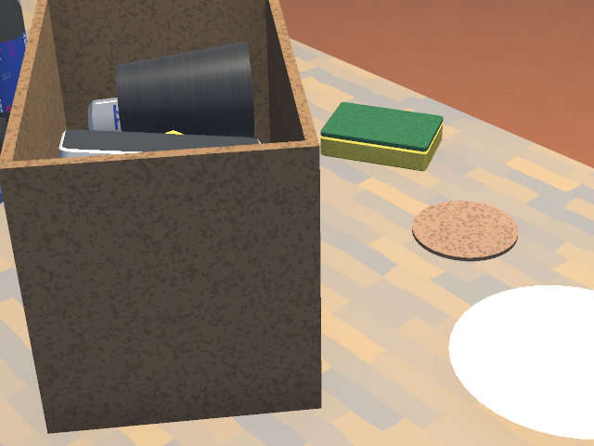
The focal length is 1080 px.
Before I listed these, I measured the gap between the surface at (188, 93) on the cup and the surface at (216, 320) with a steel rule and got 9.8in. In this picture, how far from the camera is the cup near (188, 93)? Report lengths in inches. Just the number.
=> 44
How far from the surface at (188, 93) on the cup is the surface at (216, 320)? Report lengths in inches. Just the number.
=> 9.8
